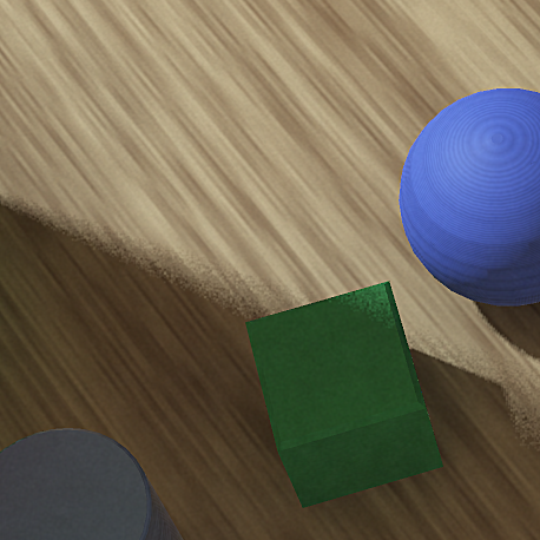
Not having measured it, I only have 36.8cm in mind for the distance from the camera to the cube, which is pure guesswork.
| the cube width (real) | 2.6cm |
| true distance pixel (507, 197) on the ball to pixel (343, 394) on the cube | 4.4cm |
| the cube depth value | 38.9cm |
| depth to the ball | 39.3cm |
